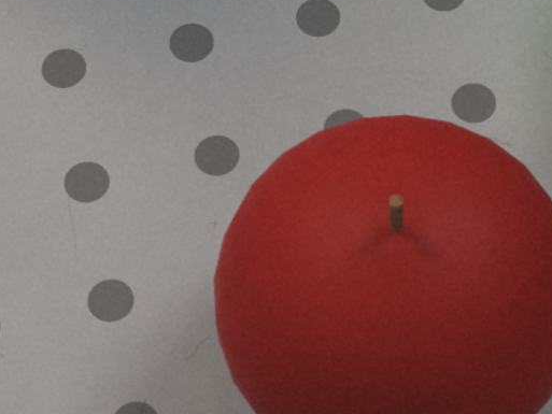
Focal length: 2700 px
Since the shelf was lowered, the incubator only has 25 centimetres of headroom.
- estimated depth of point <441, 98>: 57 centimetres
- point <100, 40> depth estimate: 58 centimetres
